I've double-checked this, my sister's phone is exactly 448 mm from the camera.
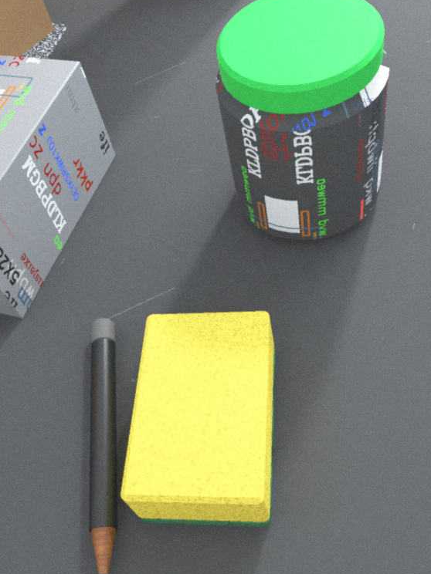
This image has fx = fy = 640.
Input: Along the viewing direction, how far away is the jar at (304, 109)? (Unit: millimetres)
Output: 275
